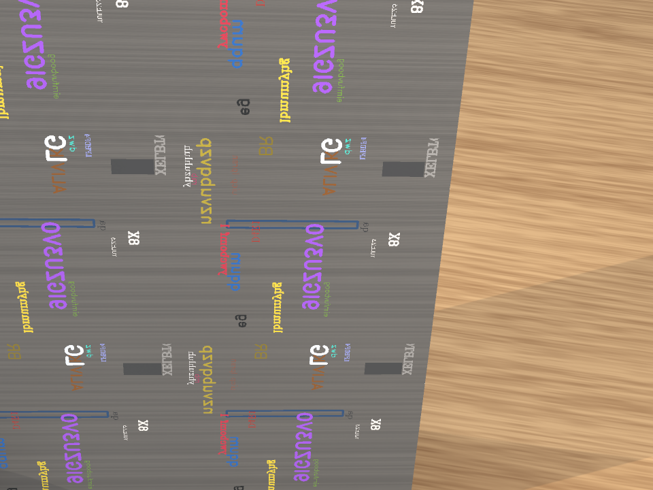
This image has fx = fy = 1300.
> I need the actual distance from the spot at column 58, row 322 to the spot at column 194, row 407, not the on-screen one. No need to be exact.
approximately 0.07 meters
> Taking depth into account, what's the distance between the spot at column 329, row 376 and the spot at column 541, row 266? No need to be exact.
approximately 0.23 meters
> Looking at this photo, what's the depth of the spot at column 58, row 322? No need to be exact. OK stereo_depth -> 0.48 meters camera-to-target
0.48 meters
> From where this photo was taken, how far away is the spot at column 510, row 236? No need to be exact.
approximately 0.72 meters
